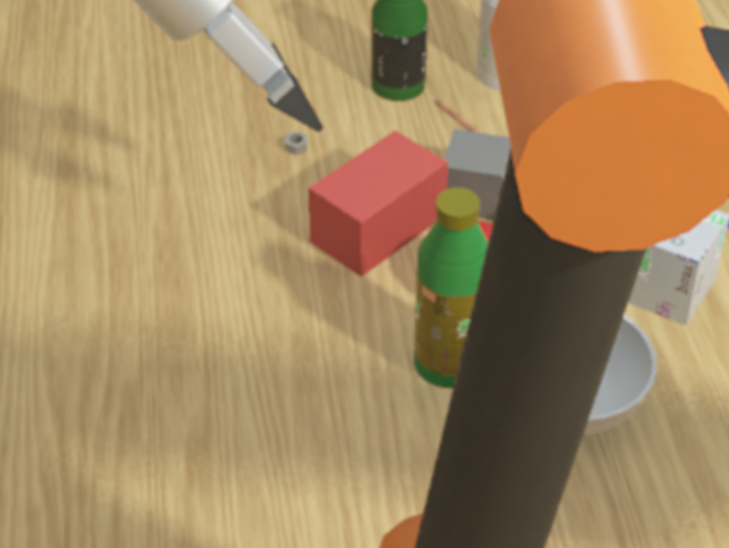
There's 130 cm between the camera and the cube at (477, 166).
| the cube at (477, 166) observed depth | 130 cm |
